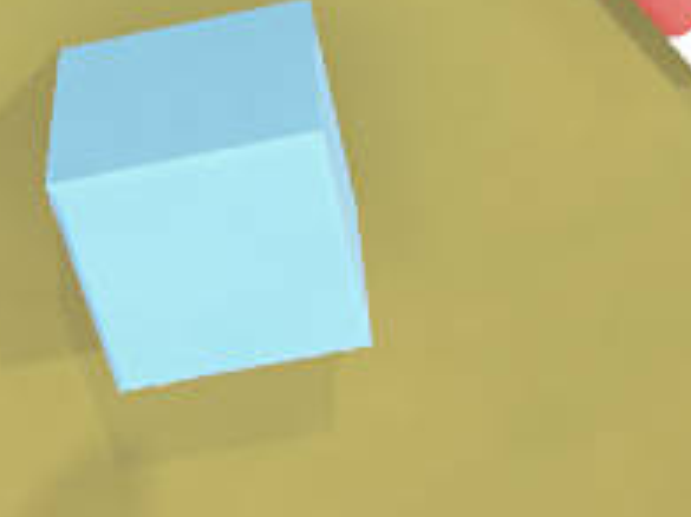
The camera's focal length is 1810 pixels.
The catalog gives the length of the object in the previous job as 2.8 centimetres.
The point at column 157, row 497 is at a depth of 30.7 centimetres.
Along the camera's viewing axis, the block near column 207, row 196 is 22.7 centimetres out.
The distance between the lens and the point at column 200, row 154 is 22.5 centimetres.
